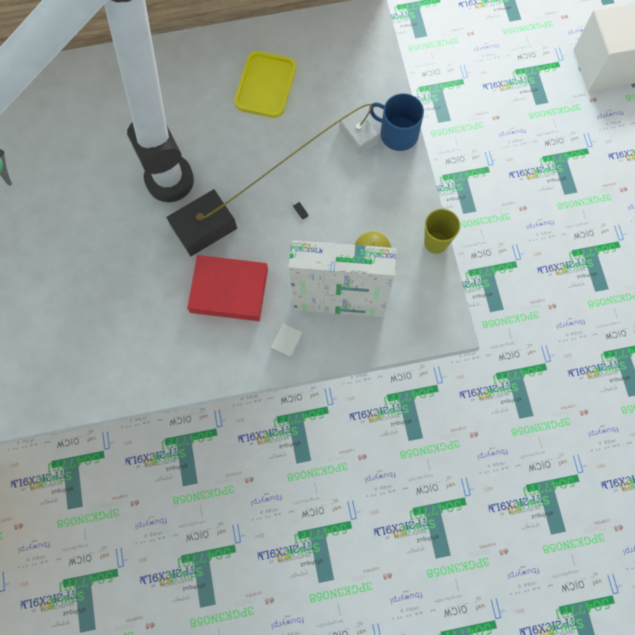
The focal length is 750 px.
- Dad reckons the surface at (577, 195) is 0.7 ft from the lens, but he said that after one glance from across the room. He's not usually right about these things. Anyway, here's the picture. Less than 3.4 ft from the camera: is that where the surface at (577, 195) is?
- No
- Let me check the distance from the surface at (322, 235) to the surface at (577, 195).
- Approx. 4.5 ft
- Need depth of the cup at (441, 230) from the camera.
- Approx. 5.5 ft
